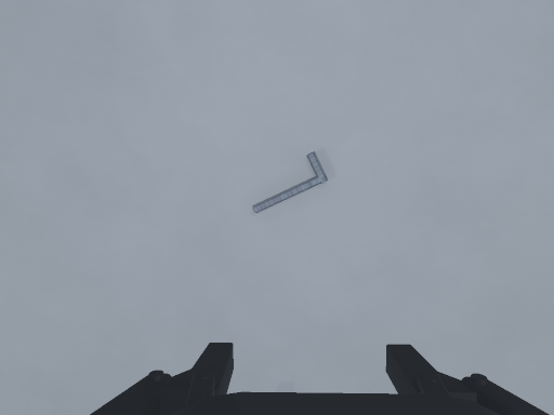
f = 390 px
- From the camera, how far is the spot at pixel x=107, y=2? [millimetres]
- Depth: 251 millimetres.
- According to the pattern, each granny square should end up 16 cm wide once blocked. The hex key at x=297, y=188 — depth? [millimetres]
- 265 millimetres, roughly.
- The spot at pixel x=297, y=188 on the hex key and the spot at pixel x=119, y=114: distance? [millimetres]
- That's roughly 132 millimetres.
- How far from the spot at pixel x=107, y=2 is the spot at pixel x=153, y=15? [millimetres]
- Around 30 millimetres, point to point.
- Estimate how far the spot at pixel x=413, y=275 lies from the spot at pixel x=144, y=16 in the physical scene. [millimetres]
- ~251 millimetres
